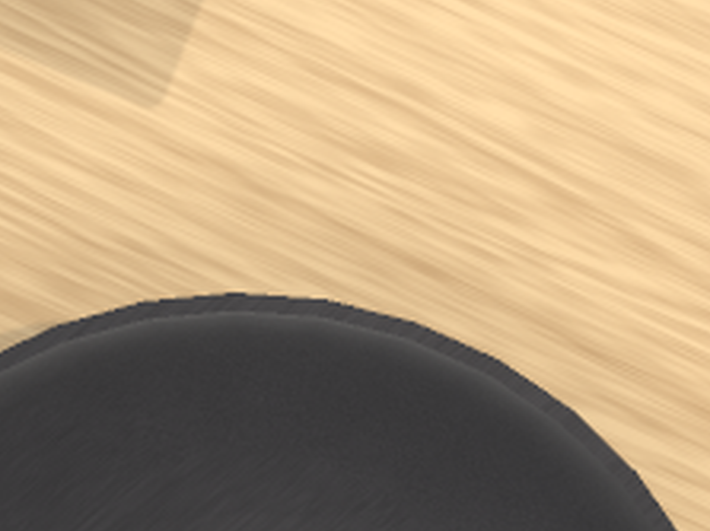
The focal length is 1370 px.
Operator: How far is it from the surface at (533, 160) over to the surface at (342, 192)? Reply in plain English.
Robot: roughly 3.7cm
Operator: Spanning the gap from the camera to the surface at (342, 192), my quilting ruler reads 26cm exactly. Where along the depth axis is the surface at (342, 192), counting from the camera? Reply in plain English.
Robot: It's 26cm.
